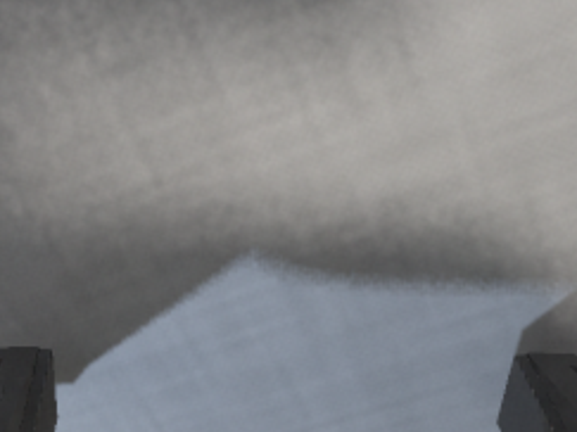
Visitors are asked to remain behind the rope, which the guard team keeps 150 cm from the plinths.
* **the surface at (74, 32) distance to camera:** 6.8 cm
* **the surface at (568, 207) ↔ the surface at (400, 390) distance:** 2.6 cm
